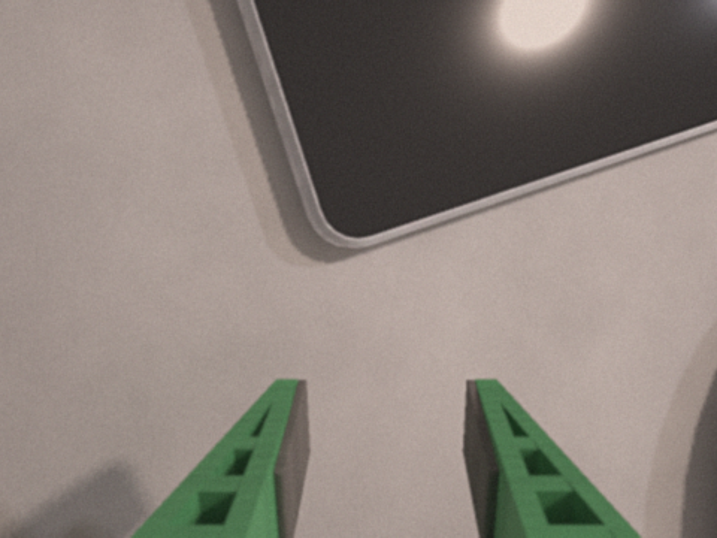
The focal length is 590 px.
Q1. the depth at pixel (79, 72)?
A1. Around 4.8 inches.

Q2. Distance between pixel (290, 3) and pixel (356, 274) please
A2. Around 2.4 inches.

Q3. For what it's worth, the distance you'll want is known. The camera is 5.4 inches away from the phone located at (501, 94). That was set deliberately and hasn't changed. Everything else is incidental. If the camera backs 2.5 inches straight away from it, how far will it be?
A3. It works out to 7.9 inches.

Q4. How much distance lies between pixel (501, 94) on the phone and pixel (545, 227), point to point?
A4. I get 1.4 inches.

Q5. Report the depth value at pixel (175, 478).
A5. That's 5.1 inches.

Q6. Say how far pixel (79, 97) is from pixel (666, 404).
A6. Straight line: 6.6 inches.

